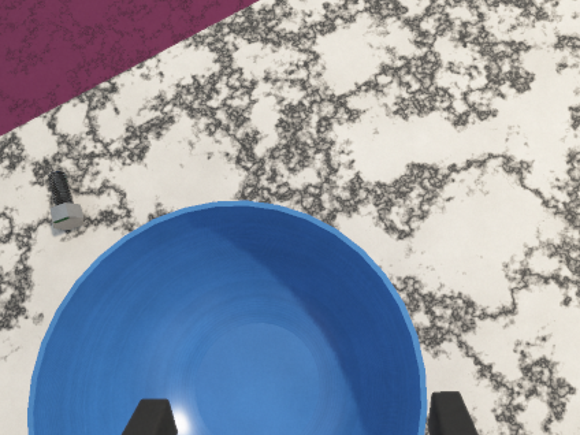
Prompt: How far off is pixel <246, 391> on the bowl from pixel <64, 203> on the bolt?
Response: 17.8cm.

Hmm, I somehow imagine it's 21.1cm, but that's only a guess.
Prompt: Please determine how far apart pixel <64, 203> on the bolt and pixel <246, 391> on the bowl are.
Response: 17.8cm.

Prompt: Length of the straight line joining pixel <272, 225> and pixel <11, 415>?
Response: 22cm.

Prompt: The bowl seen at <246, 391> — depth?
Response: 31.6cm.

